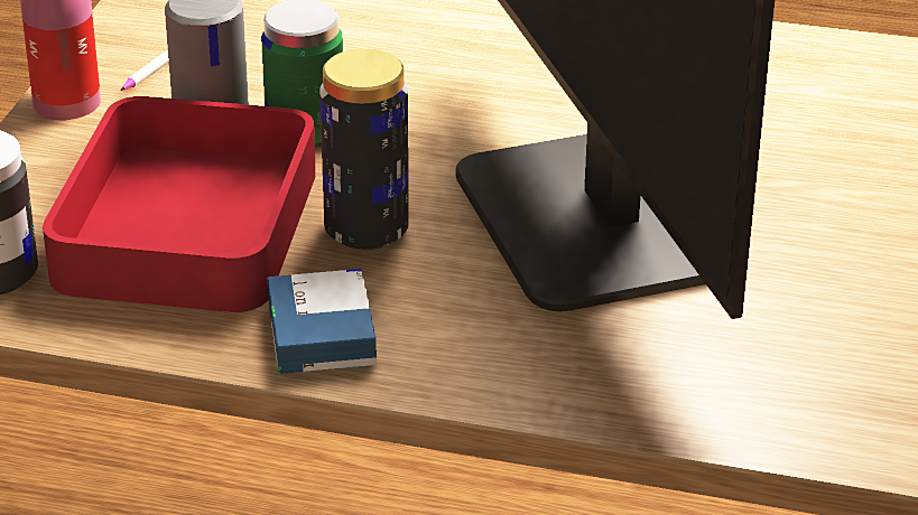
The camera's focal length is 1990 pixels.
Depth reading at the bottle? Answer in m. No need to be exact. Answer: Roughly 1.7 m.
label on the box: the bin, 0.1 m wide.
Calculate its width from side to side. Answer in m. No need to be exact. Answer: No need to estimate: it's 0.1 m.
